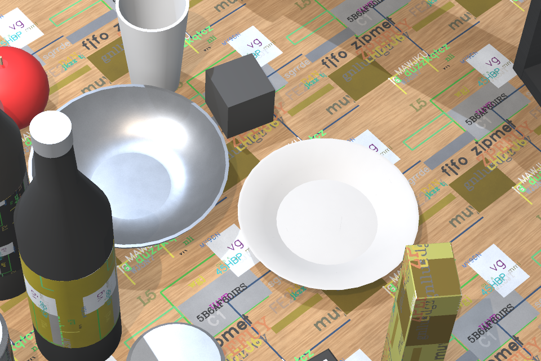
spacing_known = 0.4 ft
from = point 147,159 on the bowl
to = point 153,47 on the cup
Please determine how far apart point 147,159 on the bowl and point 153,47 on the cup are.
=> It's 0.4 ft.
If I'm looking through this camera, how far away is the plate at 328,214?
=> That's 5.1 ft.
